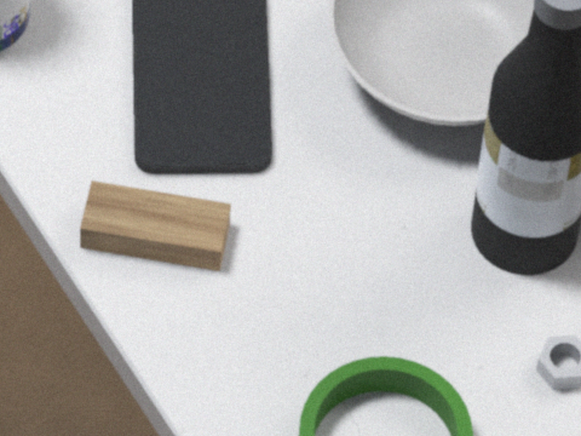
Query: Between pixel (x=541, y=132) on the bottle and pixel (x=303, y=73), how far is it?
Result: 22 centimeters
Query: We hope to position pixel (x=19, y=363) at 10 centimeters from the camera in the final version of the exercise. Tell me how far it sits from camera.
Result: 298 centimeters
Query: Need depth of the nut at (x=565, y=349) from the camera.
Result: 205 centimeters
